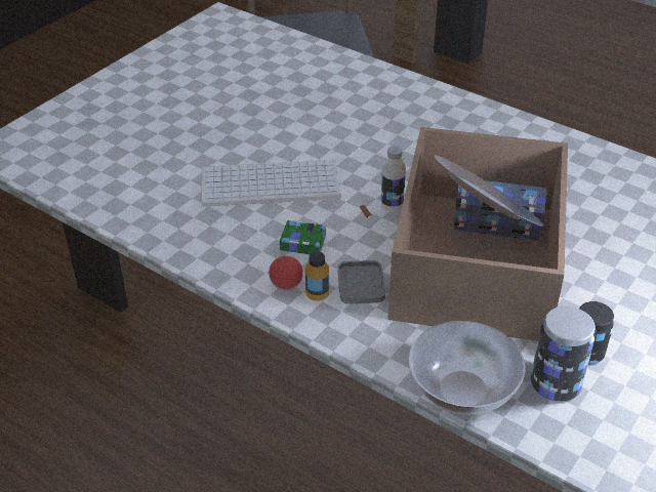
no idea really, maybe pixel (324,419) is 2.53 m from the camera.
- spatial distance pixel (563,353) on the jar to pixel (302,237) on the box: 0.61 m
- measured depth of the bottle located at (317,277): 1.82 m
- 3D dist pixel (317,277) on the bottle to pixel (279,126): 0.61 m
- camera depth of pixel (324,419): 2.82 m
